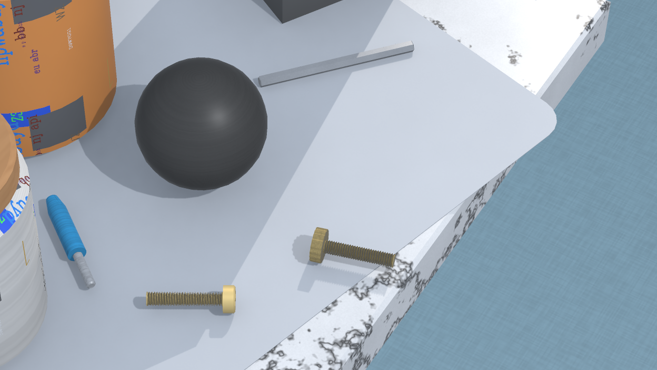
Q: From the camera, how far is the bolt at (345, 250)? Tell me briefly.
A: Estimated at 30.5 inches.
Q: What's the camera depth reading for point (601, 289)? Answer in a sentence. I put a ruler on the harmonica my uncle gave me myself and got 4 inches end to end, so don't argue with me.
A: It's about 74.5 inches away.
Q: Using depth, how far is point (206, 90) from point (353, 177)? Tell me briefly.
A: approx 3.3 inches
